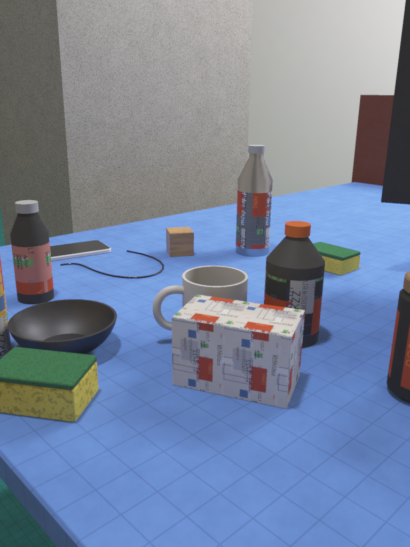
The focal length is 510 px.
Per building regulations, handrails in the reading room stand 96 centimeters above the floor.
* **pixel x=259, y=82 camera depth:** 306.5 centimeters.
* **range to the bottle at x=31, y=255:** 71.3 centimeters.
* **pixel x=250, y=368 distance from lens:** 49.5 centimeters.
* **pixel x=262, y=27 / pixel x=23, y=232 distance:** 270.4 centimeters.
